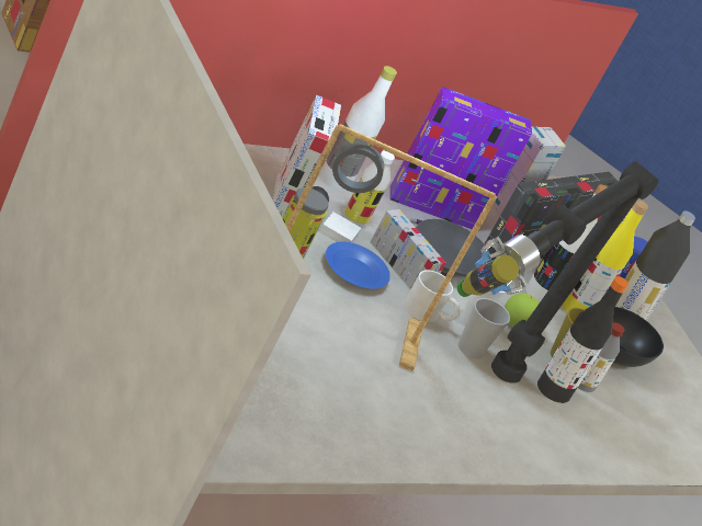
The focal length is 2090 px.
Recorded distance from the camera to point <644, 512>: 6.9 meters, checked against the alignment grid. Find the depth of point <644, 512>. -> 6.9 meters
